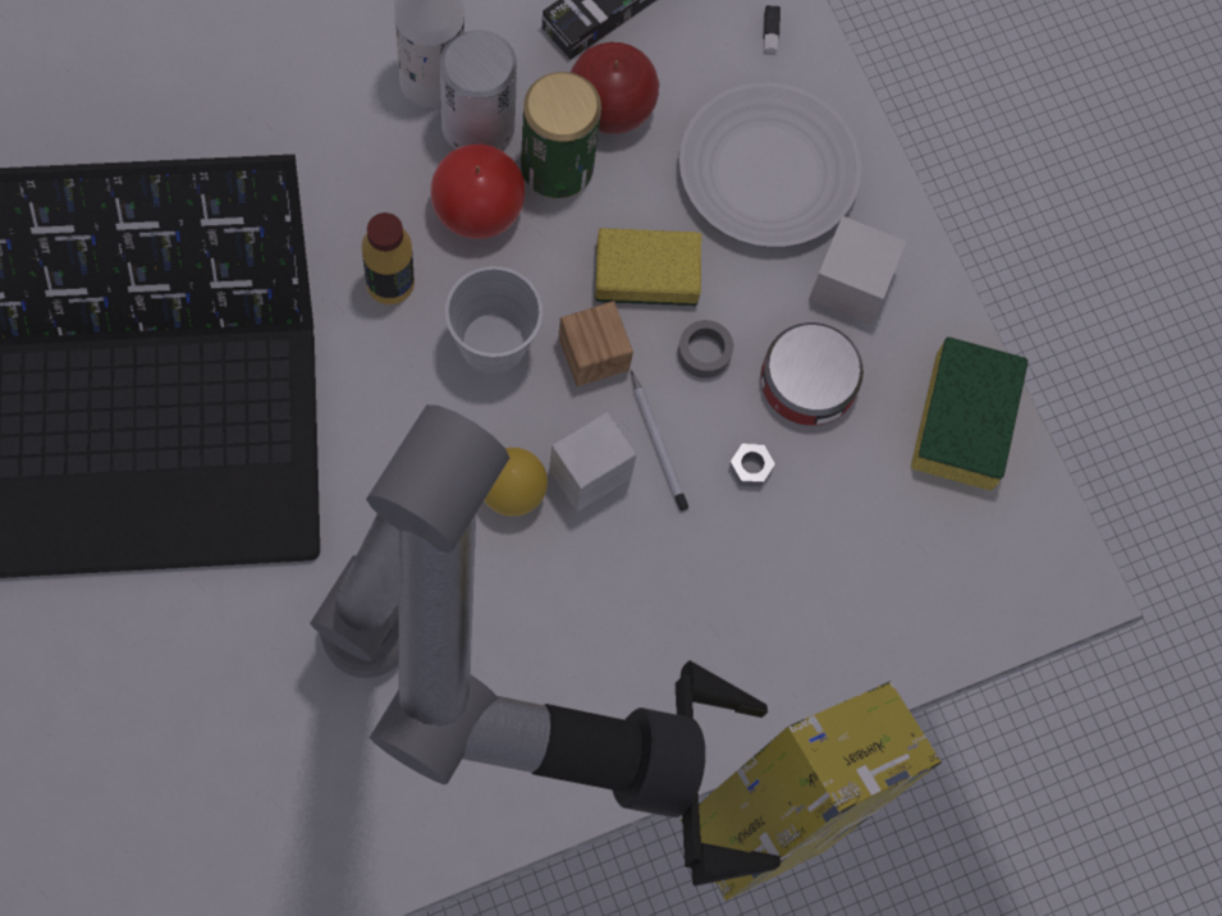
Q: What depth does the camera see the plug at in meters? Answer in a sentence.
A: The camera is separated from the plug by 1.87 m.
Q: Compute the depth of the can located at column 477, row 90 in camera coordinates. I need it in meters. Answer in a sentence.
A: The z-distance from the camera to the can located at column 477, row 90 is 1.72 m.
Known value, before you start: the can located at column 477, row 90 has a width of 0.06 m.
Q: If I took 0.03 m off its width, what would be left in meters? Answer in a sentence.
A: That would be 0.03 m.
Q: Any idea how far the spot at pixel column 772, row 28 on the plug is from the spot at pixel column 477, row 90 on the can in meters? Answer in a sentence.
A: The distance from the spot at pixel column 772, row 28 on the plug to the spot at pixel column 477, row 90 on the can is 0.3 m.
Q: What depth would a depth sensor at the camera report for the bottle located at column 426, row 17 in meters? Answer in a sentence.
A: The camera is separated from the bottle located at column 426, row 17 by 1.59 m.
